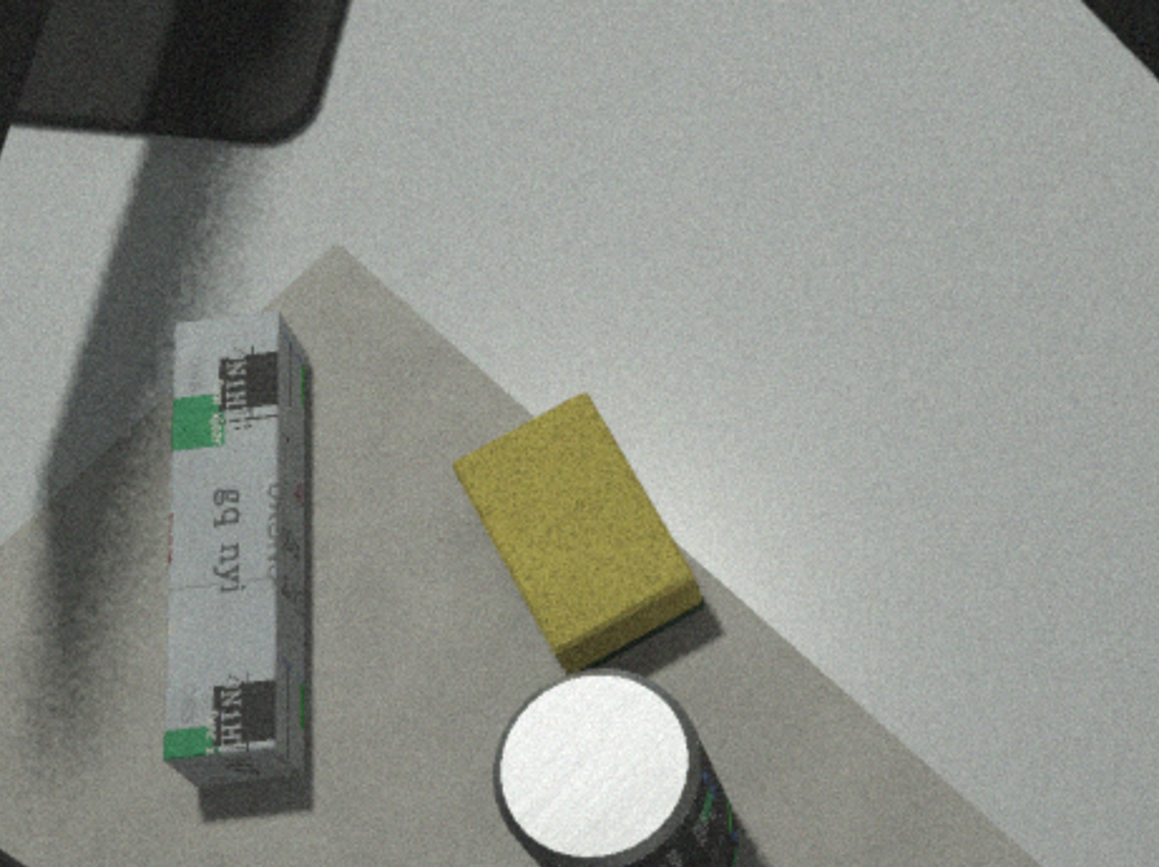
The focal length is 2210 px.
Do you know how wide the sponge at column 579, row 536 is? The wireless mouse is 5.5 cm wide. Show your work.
Depth ≈ 88.8 cm
Endpoints: (511, 572), (648, 497)
Size in the image = √((648 − 511)² + (572 − 497)²) = 156 px
True size = depth × size in the image ÷ focal length = 88.8 × 156 ÷ 2210 = 6.3 cm
